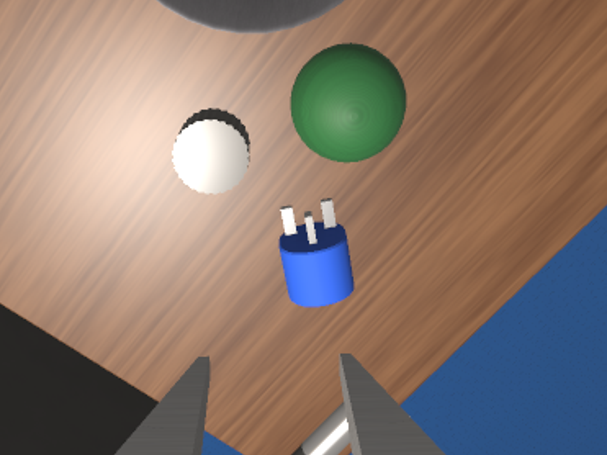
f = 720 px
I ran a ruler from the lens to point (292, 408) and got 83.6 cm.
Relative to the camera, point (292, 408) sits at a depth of 83.6 cm.
